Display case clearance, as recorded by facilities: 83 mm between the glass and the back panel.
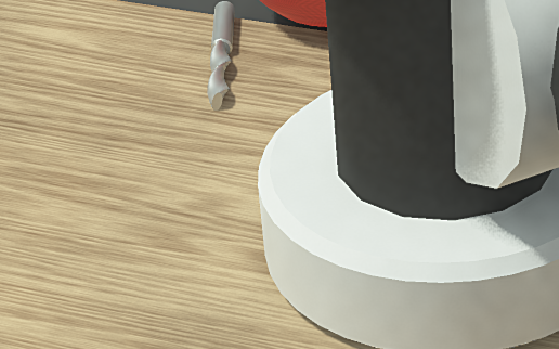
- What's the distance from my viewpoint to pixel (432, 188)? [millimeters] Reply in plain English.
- Looks like 544 mm.
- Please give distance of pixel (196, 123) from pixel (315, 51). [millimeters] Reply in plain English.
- That's roughly 62 mm.
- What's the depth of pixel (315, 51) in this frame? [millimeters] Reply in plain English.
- Looks like 704 mm.
